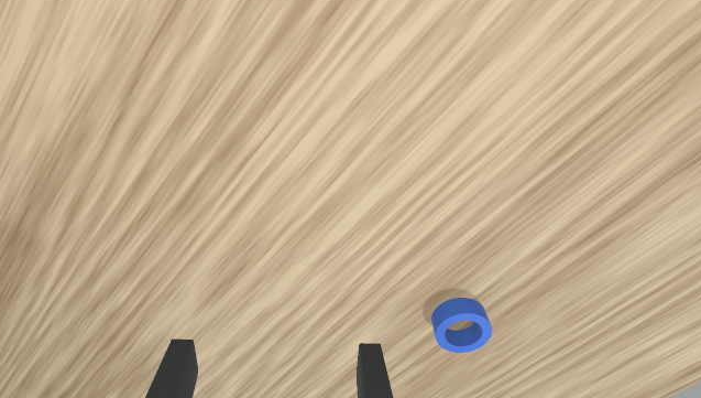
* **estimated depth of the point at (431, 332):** 437 mm.
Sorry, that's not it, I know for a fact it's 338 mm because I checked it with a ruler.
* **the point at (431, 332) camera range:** 338 mm.
